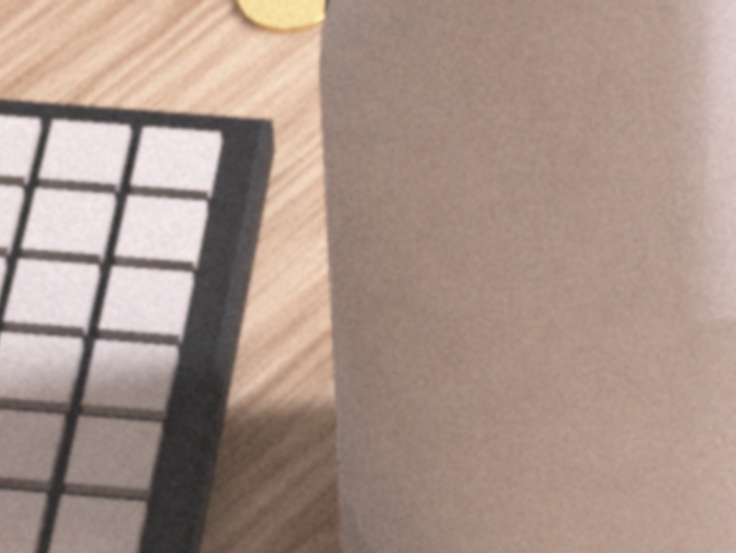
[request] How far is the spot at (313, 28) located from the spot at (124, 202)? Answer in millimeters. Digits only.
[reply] 74
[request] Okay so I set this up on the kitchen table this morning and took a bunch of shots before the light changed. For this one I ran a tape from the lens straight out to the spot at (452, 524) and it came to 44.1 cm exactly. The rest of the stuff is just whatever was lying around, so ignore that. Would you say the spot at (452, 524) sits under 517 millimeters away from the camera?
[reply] Yes
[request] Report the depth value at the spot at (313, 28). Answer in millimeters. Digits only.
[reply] 732
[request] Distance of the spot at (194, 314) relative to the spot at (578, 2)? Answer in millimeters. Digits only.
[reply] 289
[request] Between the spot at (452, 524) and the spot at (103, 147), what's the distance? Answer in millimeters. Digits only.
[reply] 263
